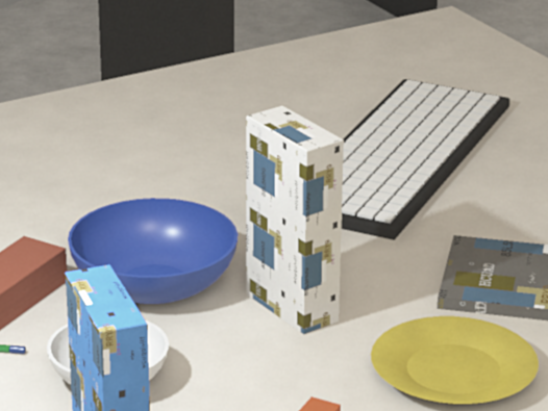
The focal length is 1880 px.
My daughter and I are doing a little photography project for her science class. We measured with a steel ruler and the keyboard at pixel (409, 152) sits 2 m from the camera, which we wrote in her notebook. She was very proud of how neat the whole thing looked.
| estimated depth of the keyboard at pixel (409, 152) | 2 m. |
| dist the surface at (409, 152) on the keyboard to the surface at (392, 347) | 0.39 m. |
